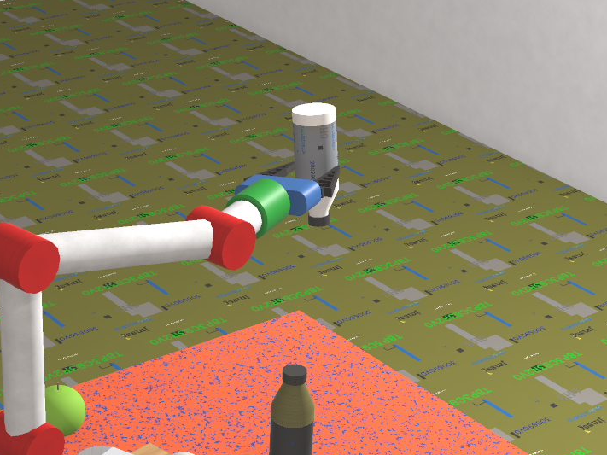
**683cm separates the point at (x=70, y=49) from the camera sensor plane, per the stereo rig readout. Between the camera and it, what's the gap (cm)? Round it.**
683

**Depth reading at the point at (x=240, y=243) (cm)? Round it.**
214

